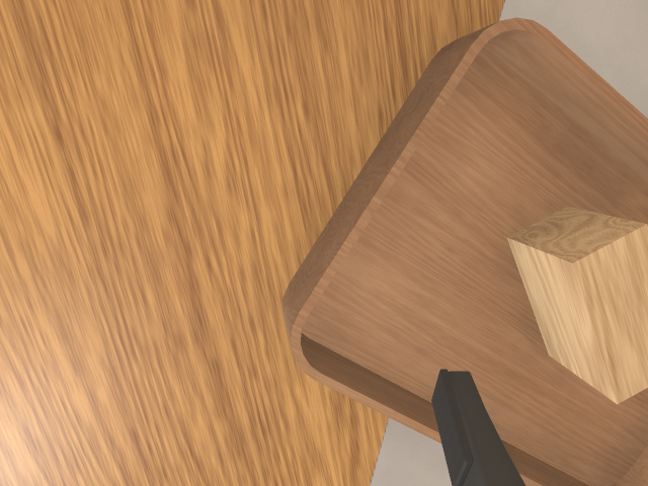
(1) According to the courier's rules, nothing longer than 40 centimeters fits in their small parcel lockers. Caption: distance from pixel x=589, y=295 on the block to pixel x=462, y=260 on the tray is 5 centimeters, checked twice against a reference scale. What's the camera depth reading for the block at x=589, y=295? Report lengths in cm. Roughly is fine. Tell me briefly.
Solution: Seen from the camera, the block at x=589, y=295 lies at a depth of 16 centimeters.
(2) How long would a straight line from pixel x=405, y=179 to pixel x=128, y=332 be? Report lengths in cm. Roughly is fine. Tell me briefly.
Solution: Measured point to point, pixel x=405, y=179 and pixel x=128, y=332 are 13 centimeters apart.
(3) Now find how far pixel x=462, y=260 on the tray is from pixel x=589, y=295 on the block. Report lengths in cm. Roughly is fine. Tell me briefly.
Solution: The distance from pixel x=589, y=295 on the block to pixel x=462, y=260 on the tray is 5 centimeters.
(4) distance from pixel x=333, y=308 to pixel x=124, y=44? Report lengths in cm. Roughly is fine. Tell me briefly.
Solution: As the crow flies, pixel x=333, y=308 to pixel x=124, y=44 is 12 centimeters.
